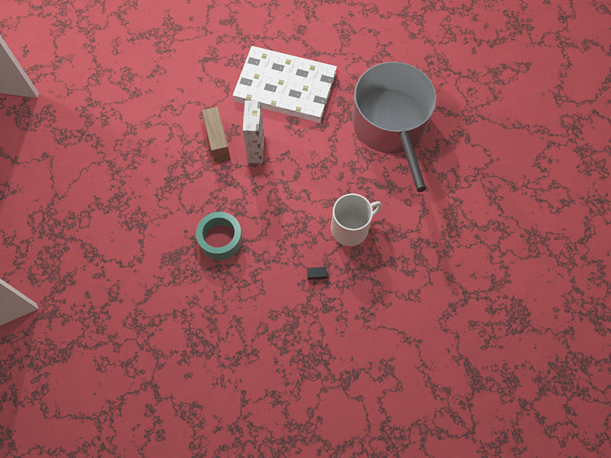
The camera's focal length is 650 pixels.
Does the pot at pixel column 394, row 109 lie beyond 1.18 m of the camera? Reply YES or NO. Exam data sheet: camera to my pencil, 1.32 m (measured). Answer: YES
